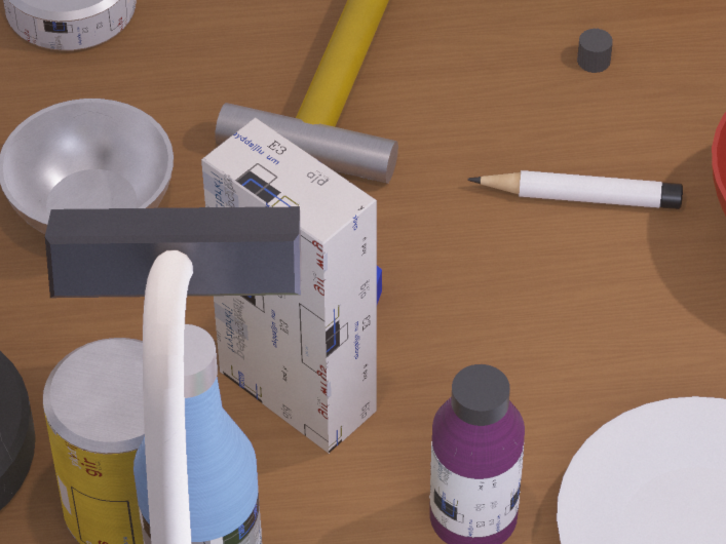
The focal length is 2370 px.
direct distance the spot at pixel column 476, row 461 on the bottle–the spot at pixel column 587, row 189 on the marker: 0.27 meters
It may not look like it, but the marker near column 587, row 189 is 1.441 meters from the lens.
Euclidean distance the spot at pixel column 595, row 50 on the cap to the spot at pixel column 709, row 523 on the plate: 0.351 meters
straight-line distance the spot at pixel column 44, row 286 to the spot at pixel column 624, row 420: 0.355 meters
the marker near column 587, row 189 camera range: 1.441 meters
